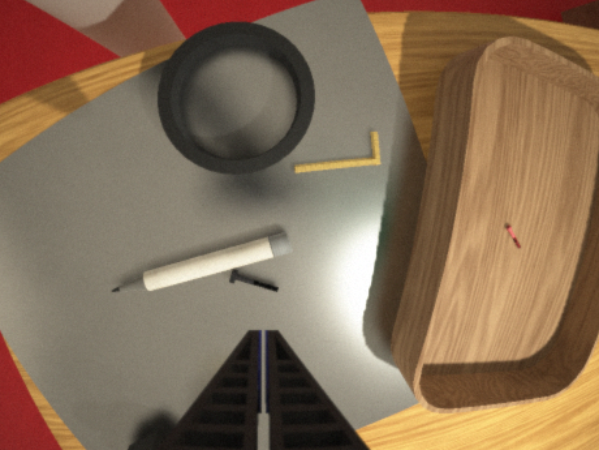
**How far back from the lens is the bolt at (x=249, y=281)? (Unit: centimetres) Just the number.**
24.4

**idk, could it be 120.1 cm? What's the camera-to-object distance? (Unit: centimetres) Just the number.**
24.4

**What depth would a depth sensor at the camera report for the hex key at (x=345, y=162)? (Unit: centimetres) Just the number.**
23.7

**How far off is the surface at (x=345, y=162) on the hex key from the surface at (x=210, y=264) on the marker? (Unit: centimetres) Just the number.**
11

